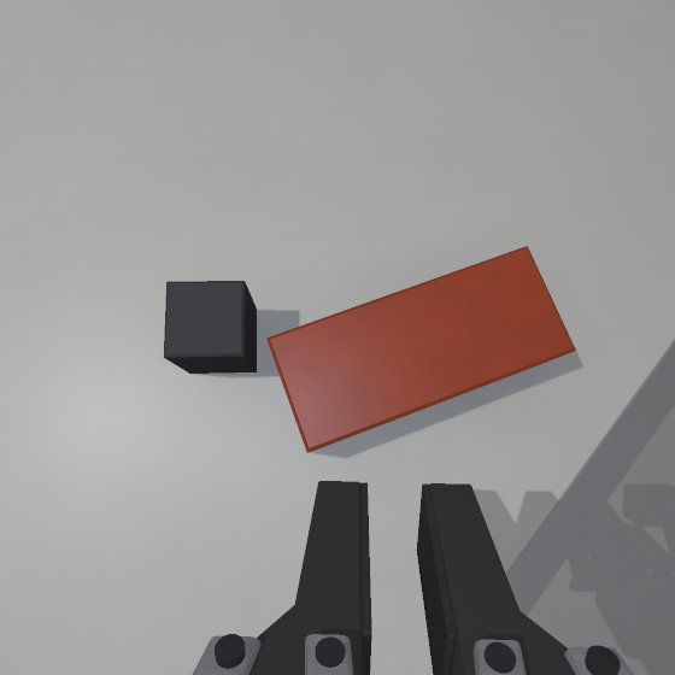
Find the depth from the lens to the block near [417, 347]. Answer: about 22.8 centimetres
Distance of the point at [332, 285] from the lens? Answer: about 27.4 centimetres
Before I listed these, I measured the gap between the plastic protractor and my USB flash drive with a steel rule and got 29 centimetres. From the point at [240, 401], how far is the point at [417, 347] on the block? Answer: about 9 centimetres
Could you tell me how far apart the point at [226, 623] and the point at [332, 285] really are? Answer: about 16.4 centimetres
